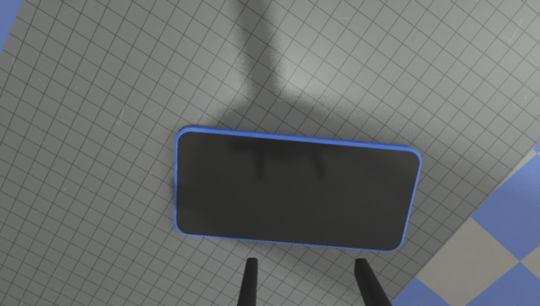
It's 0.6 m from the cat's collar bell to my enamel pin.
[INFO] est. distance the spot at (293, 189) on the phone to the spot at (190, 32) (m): 0.12
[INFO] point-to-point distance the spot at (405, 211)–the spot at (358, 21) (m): 0.12
